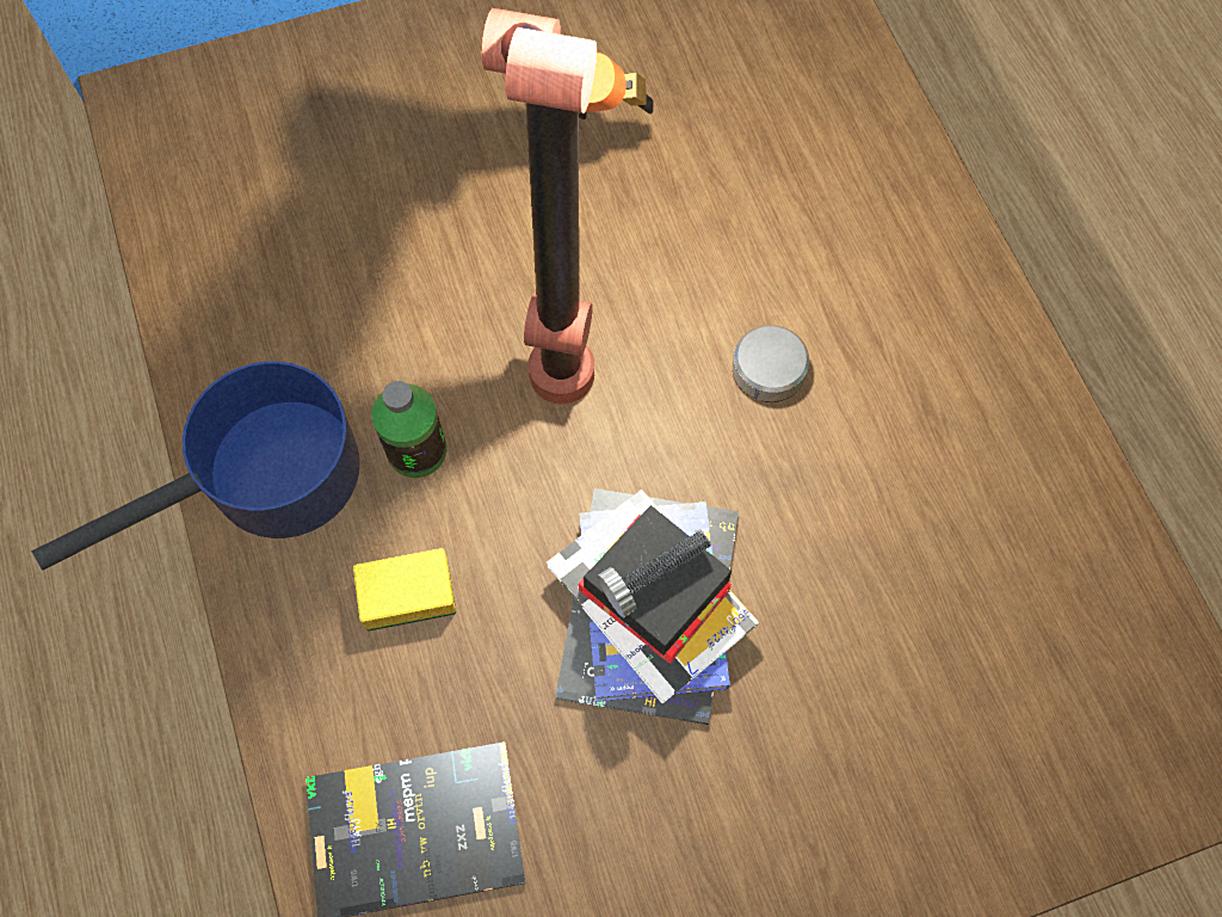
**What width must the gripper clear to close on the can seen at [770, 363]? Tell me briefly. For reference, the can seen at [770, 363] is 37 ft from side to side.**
That 37 ft doesn't fit this picture. I'd estimate 0.3 ft.

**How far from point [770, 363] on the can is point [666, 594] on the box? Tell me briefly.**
approx 1.1 ft

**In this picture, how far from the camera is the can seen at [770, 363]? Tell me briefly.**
The can seen at [770, 363] sits about 4.7 ft away.

